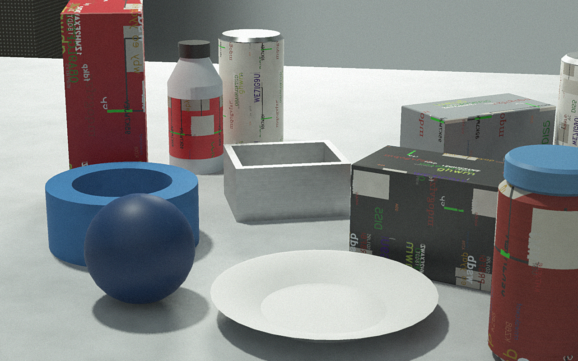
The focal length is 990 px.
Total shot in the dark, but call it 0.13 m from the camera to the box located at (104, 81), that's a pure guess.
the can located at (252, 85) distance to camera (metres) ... 0.98
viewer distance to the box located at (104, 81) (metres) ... 0.81
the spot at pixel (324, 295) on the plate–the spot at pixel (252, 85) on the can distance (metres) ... 0.37
